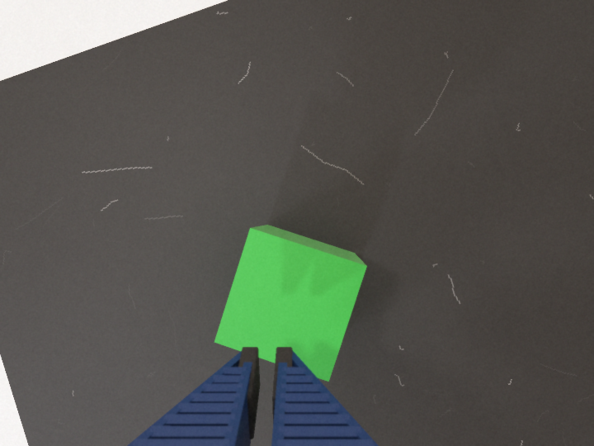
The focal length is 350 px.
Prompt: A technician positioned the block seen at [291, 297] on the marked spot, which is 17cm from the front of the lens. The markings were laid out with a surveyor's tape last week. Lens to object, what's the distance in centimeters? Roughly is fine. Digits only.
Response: 17

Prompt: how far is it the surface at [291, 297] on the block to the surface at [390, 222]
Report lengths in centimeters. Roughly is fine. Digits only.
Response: 9

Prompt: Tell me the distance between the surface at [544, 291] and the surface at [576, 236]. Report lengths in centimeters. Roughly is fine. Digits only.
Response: 4

